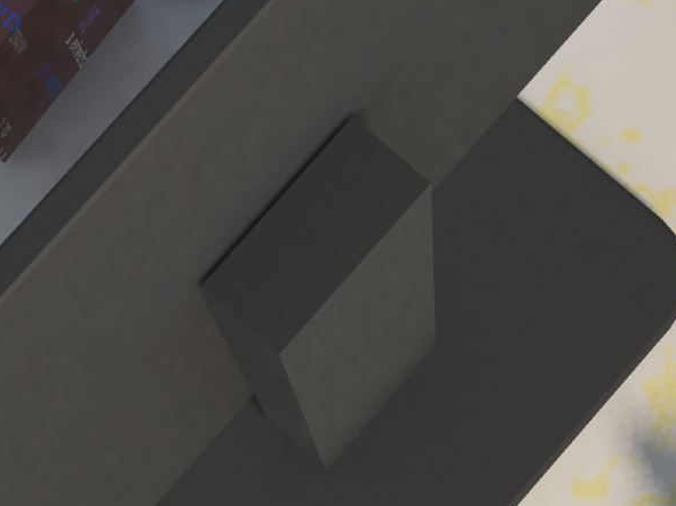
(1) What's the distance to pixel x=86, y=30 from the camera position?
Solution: ~970 mm
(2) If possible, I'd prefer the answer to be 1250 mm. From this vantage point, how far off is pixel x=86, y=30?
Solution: ~970 mm
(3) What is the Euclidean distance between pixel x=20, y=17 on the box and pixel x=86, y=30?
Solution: ~70 mm
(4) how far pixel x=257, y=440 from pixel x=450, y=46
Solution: ~244 mm
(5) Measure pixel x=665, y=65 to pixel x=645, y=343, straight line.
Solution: ~98 mm
